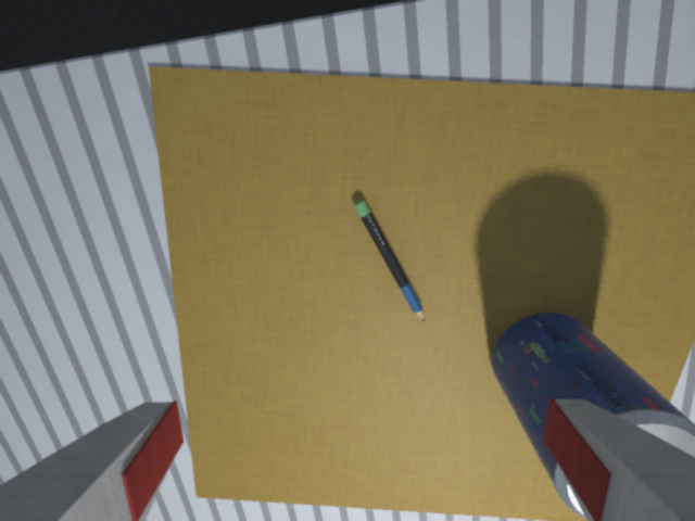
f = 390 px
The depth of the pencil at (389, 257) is 10.4 inches.
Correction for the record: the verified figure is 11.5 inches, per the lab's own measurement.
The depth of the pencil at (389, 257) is 11.5 inches.
